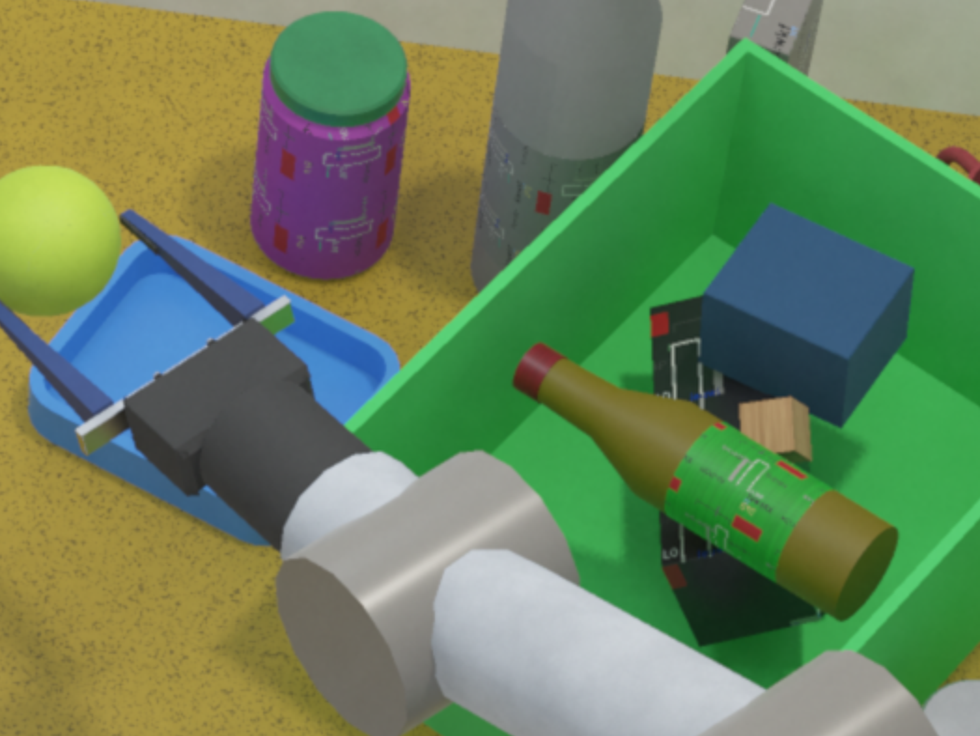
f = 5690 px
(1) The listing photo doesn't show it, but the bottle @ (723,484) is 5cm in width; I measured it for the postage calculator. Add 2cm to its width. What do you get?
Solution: 7cm
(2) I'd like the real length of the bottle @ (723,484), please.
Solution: 20cm
